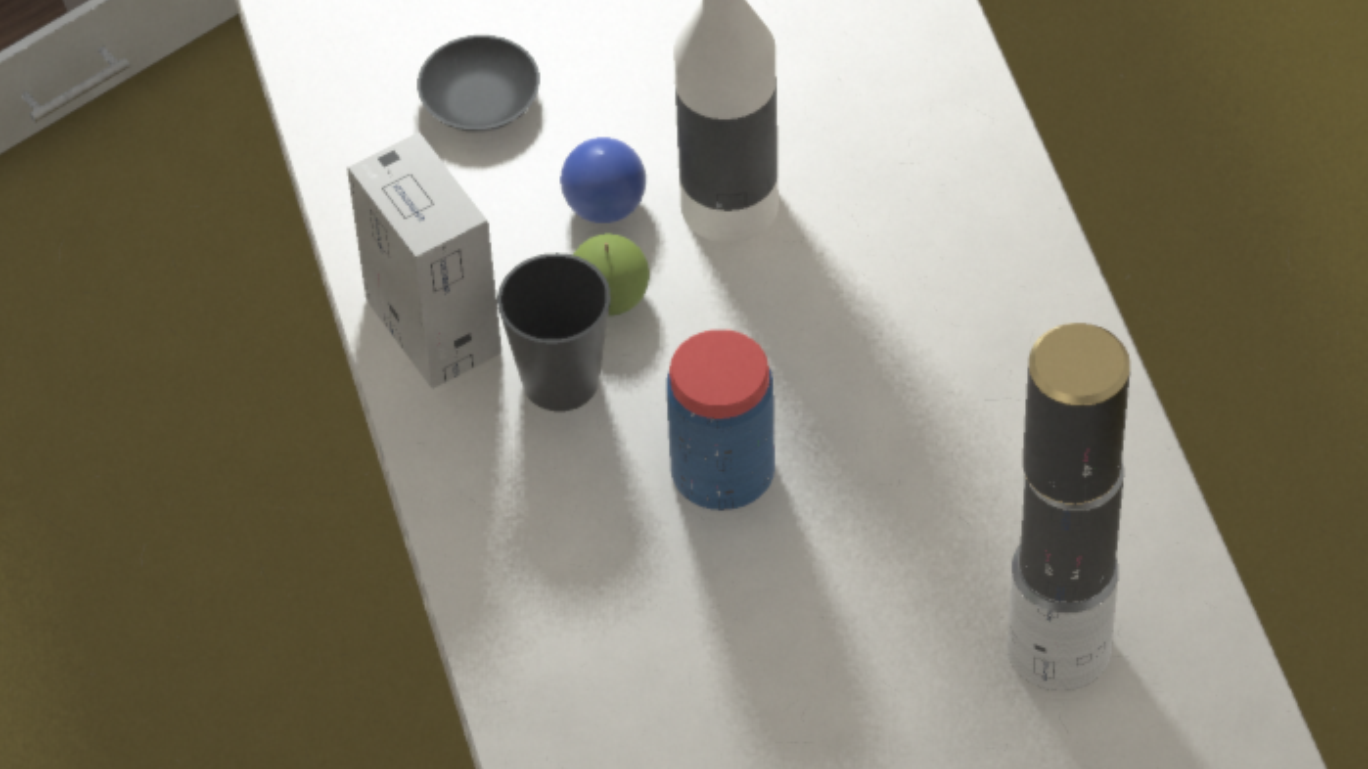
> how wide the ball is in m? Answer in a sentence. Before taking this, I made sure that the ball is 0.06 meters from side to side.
The answer is 0.06 meters.
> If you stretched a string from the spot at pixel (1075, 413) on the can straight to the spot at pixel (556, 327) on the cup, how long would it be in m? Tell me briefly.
Straight line: 0.53 meters.
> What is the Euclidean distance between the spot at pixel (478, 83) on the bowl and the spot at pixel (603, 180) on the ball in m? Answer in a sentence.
I get 0.17 meters.
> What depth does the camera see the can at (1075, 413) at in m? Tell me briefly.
2.62 meters from the camera.
